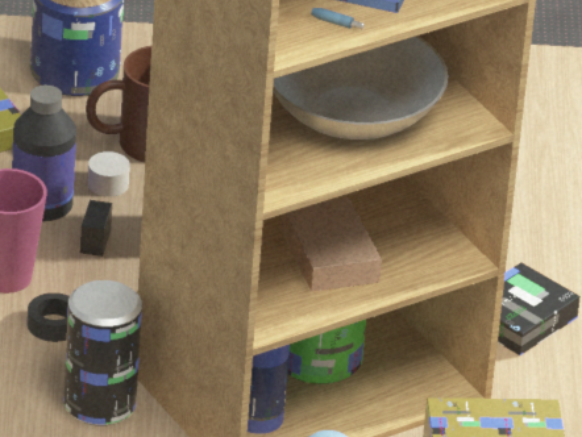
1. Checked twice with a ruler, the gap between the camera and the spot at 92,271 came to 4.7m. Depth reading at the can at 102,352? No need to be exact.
Depth: 4.5m.
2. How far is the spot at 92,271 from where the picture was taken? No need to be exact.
Based on your figure, 4.7m.
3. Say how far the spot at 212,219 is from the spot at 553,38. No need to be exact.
Straight line: 2.2m.
